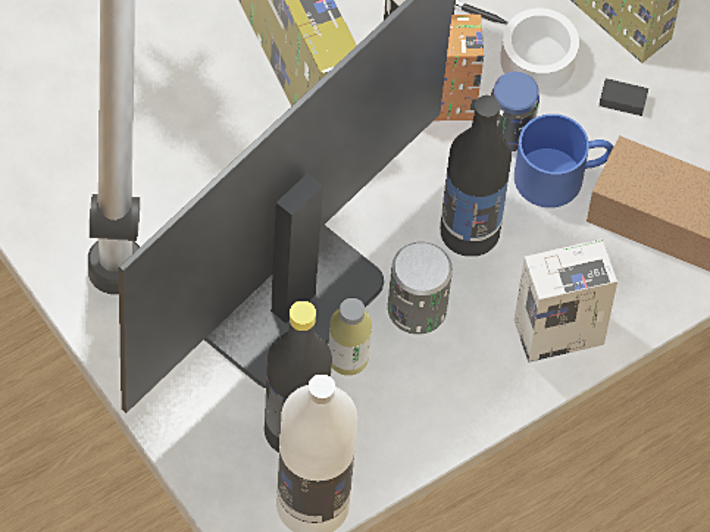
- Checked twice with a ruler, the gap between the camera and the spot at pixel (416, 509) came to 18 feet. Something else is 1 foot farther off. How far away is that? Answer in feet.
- That would be 19 feet.
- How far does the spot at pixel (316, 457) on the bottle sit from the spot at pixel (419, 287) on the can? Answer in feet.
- I get 1.1 feet.
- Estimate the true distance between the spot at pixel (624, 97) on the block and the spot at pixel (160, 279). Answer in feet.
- It comes to 2.7 feet.
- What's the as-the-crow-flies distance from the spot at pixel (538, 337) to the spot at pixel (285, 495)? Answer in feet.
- It comes to 1.3 feet.
